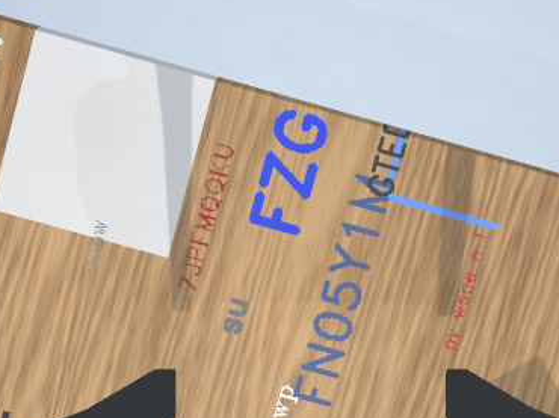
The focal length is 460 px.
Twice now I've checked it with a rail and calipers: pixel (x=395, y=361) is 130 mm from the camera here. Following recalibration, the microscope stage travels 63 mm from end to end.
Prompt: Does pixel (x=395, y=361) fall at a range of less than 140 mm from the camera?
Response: Yep.

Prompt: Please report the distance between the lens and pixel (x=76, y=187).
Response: About 137 mm.

